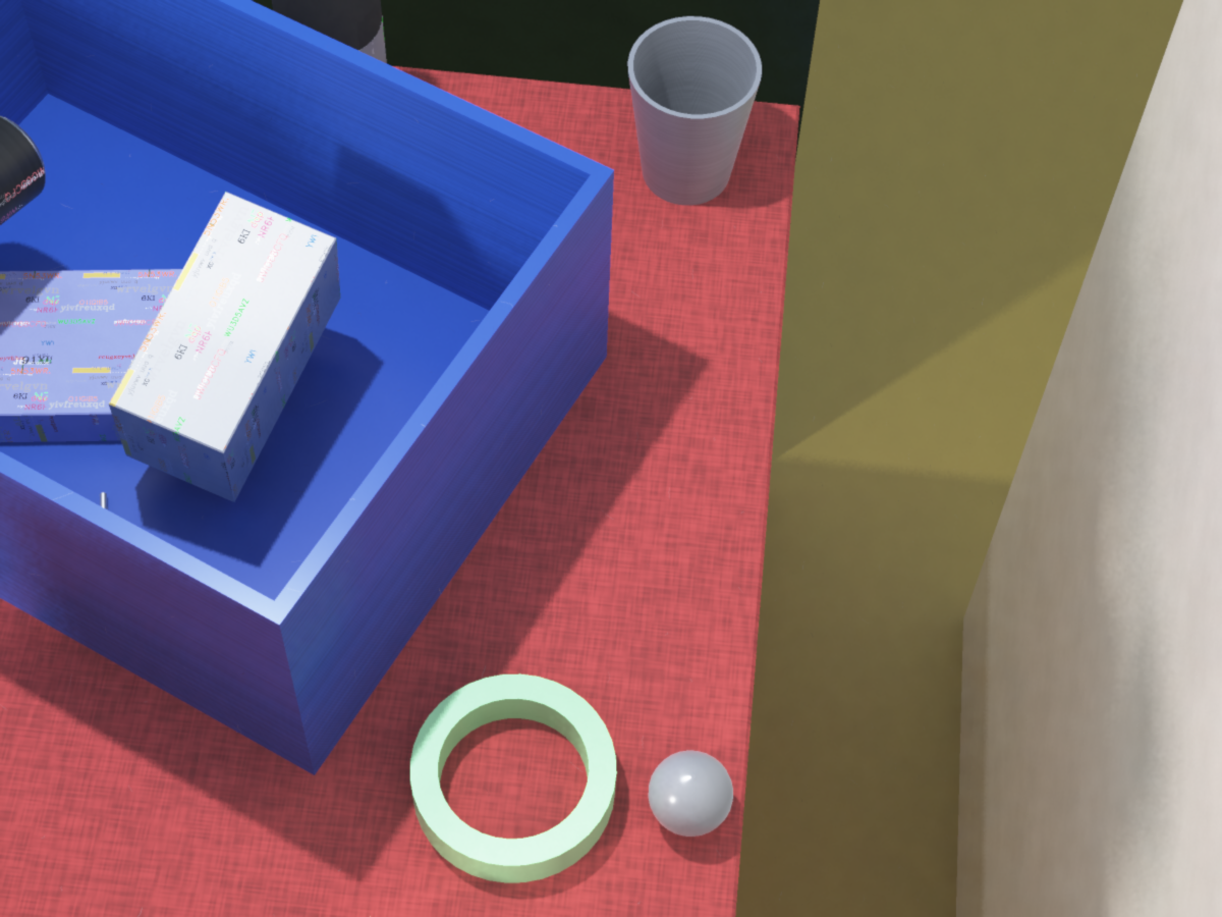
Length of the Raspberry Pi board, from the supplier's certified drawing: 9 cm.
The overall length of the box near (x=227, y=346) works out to 15 cm.
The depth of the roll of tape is 112 cm.
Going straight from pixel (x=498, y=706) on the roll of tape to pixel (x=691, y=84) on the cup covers 41 cm.
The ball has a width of 4 cm.
